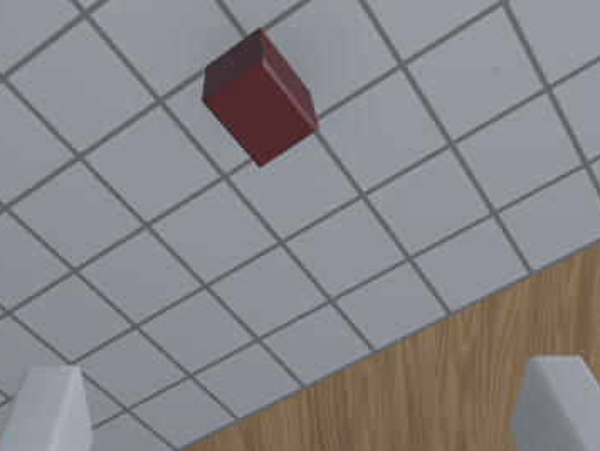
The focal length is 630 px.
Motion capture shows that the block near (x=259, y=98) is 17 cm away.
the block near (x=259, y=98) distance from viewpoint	17 cm
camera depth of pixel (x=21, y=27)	18 cm
